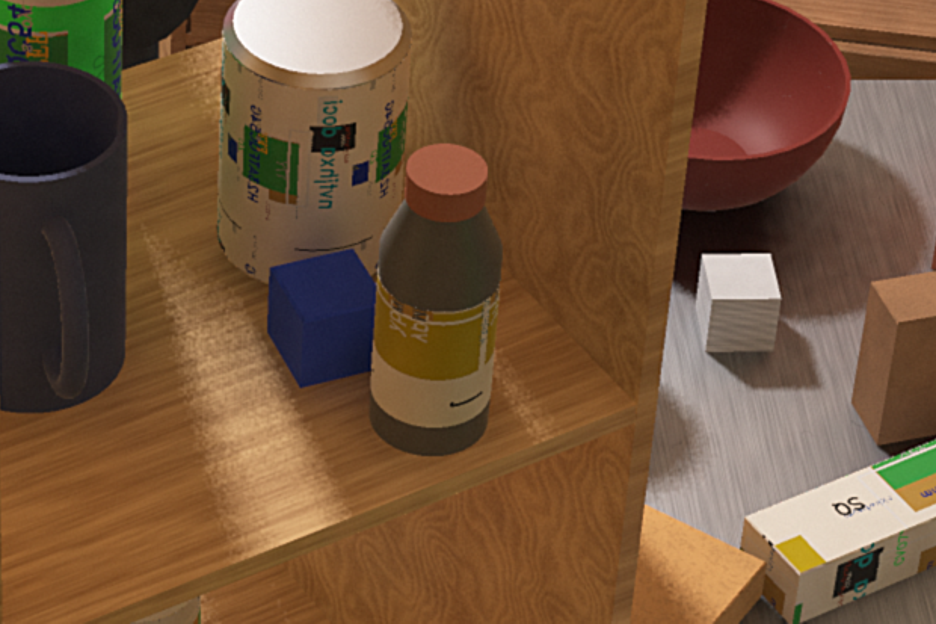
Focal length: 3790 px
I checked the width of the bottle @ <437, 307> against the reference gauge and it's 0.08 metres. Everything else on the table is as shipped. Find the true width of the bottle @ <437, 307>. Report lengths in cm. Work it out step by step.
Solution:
Actual size = 8.0 cm (from the question)
So the width is 8.0 cm.
